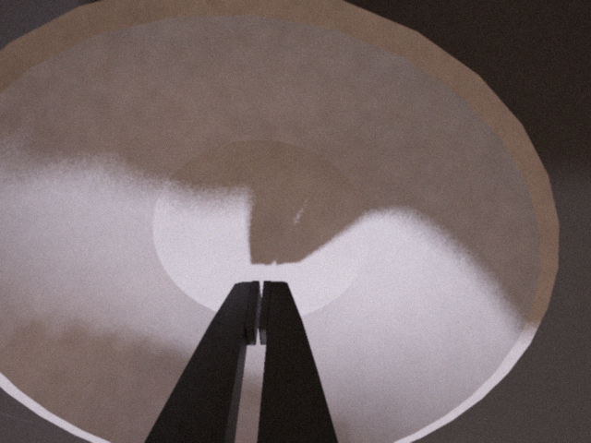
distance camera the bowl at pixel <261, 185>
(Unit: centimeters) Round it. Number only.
8
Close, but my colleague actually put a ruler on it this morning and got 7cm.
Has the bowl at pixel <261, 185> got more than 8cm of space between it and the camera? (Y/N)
N
